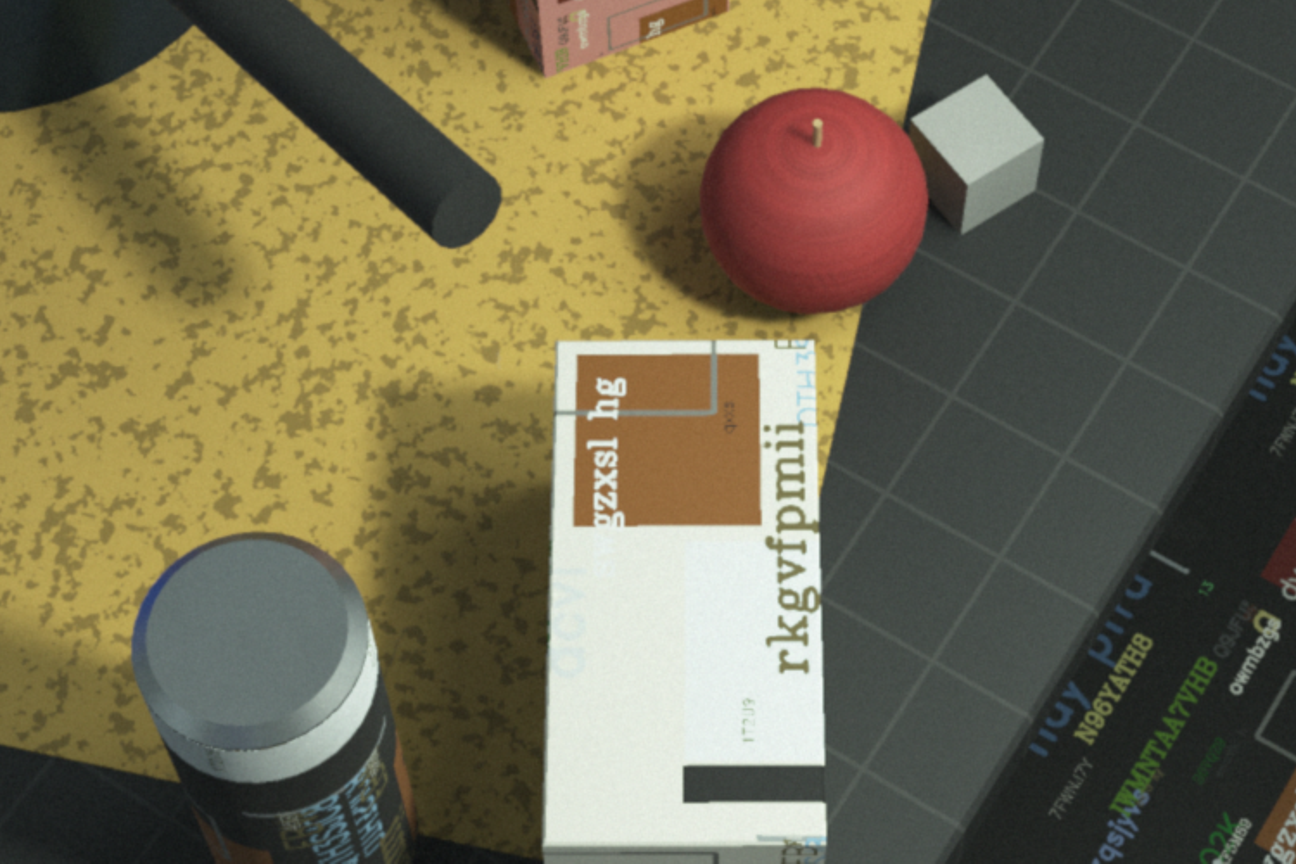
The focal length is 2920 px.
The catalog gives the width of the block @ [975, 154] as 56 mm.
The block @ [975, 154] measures 56 mm across.
